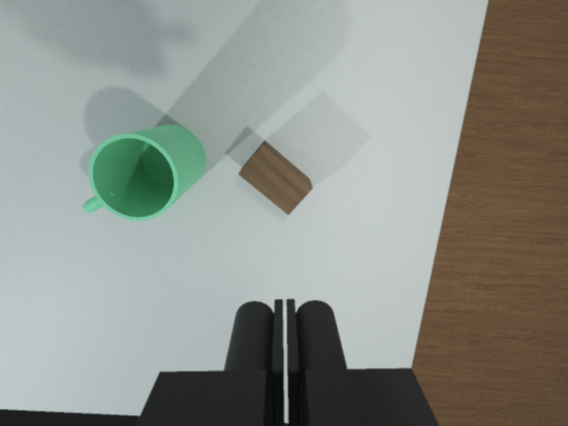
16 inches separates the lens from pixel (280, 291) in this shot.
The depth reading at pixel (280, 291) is 16 inches.
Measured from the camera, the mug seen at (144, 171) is 14 inches away.
